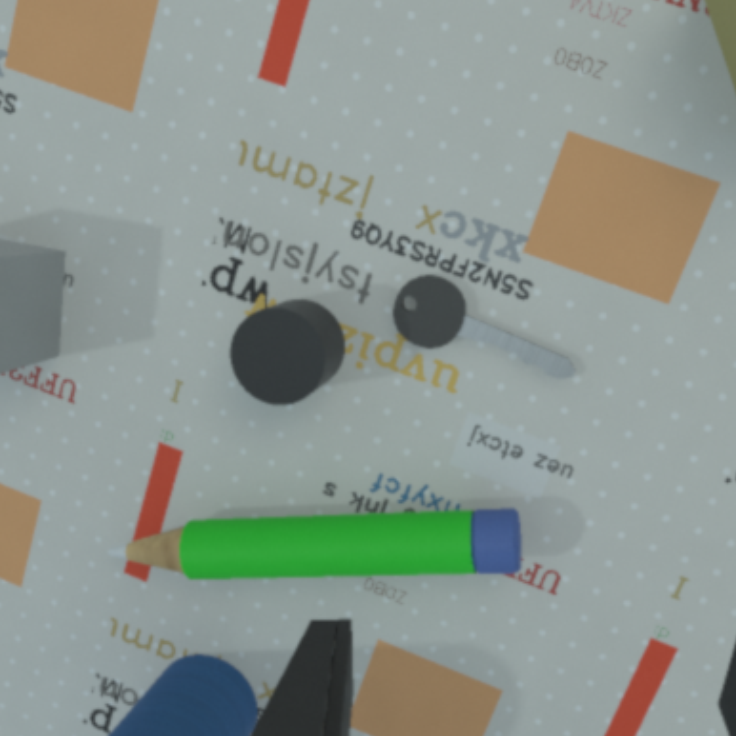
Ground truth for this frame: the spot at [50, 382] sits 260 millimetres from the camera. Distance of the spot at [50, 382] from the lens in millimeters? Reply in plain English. Measured from the camera, the spot at [50, 382] is 260 millimetres away.
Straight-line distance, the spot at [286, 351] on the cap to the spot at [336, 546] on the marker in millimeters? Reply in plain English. The spot at [286, 351] on the cap and the spot at [336, 546] on the marker are 55 millimetres apart.
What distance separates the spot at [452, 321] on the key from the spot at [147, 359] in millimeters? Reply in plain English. As the crow flies, the spot at [452, 321] on the key to the spot at [147, 359] is 90 millimetres.
